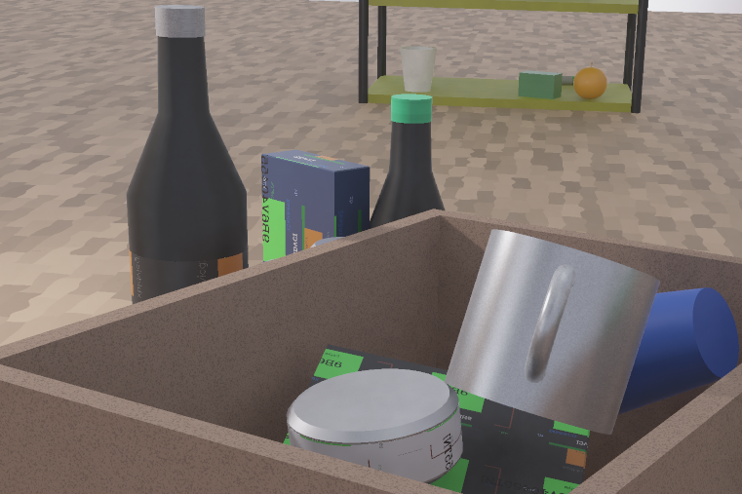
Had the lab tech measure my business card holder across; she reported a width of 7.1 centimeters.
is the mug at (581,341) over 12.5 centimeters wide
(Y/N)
N
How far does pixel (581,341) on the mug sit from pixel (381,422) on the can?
10.2 centimeters
